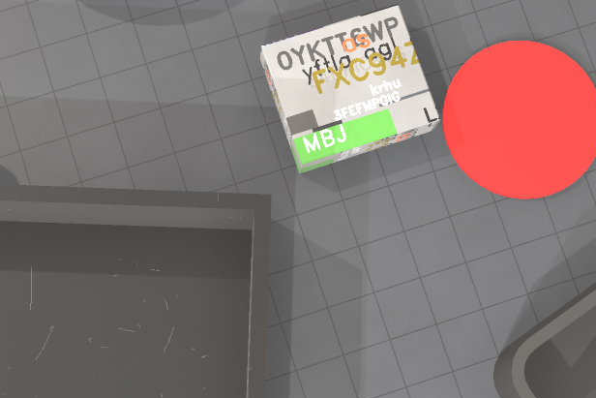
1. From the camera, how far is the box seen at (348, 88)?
It's 0.788 m away.
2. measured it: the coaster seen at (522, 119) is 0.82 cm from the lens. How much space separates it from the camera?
It looks closer to 0.816 m, so I'd double-check that 0.82 cm.
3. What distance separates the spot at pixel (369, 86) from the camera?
Roughly 0.789 m from the viewpoint.
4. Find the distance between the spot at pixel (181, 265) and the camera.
Maybe 0.792 m.
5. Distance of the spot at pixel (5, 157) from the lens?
Its depth is about 0.801 m.
